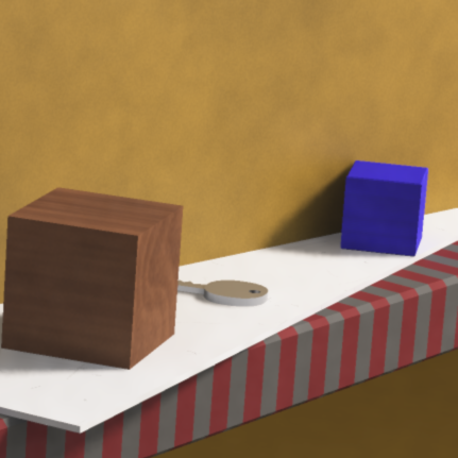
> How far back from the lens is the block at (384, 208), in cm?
Approximately 95.6 cm
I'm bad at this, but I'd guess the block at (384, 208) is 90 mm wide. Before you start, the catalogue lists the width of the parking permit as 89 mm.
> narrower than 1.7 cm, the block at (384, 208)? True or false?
False
